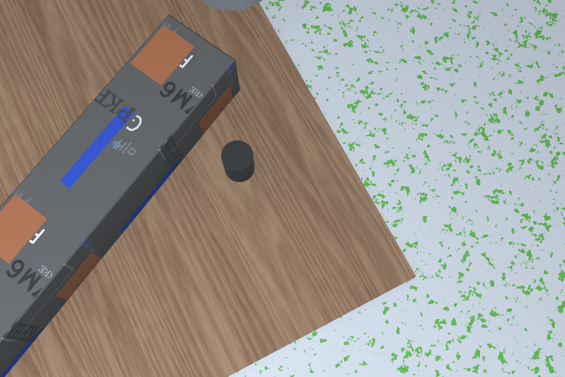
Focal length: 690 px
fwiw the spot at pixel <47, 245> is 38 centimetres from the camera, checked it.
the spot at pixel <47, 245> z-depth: 38 centimetres
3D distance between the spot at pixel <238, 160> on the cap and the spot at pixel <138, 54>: 9 centimetres
